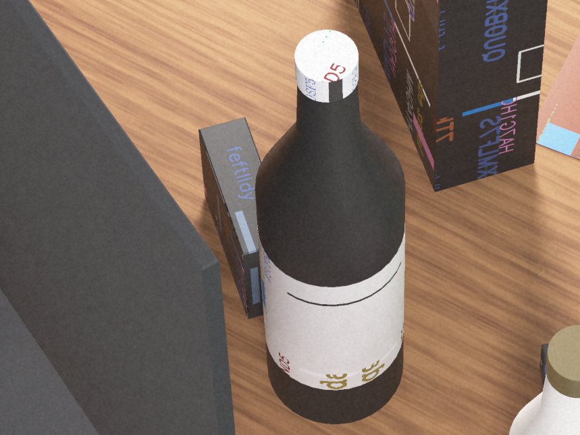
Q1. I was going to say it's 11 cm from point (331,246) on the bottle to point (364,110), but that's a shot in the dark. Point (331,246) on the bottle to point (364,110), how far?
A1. 28.1 cm

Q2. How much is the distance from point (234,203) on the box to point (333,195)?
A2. 17.8 cm

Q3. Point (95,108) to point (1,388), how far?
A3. 48.2 cm

